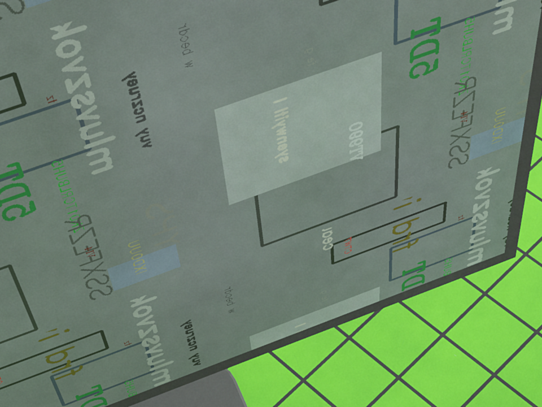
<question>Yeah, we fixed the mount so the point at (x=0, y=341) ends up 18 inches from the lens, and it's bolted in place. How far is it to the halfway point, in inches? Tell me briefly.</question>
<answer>That comes to 9 inches.</answer>
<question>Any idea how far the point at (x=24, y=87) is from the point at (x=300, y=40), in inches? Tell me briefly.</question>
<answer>Straight line: 3.5 inches.</answer>
